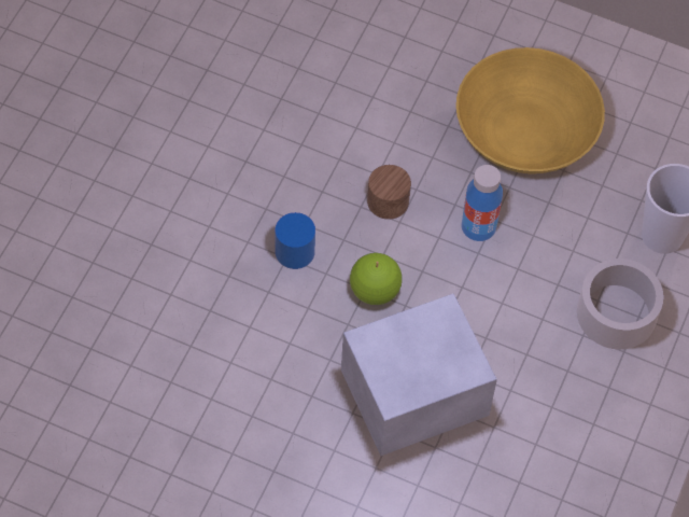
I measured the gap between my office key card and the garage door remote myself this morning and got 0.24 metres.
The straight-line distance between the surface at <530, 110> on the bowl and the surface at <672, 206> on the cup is 0.22 metres.
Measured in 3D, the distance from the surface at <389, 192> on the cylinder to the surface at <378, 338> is 0.23 metres.
